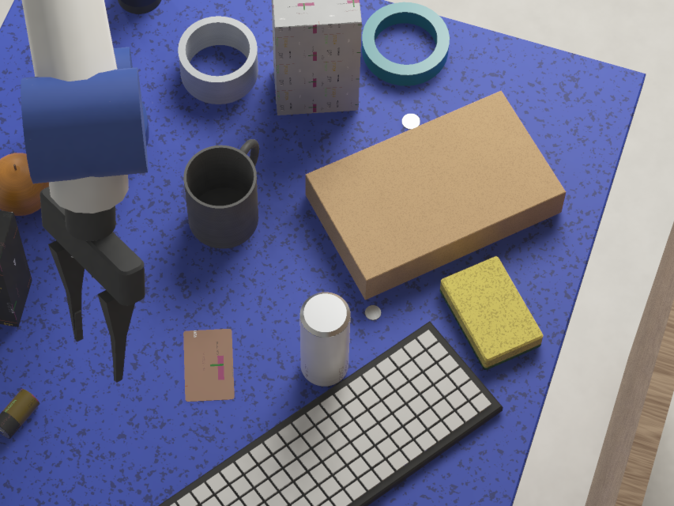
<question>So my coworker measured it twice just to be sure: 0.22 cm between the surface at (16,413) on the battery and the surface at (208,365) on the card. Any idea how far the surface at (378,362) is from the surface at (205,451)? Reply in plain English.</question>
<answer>My estimate is 0.21 metres.</answer>
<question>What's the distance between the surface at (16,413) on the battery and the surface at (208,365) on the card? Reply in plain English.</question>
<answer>I think there's been a mix-up: it looks like 0.22 metres, not 0.22 cm.</answer>
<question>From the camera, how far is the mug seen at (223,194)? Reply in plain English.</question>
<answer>Its depth is about 2.29 metres.</answer>
